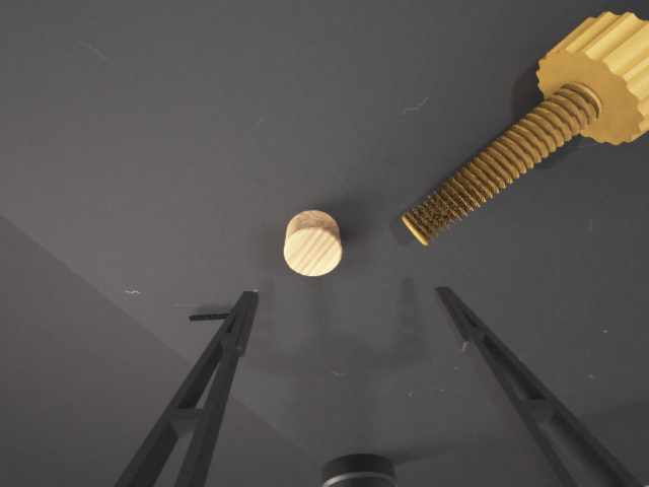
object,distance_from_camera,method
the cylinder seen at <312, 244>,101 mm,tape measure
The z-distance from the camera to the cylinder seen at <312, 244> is 101 mm.
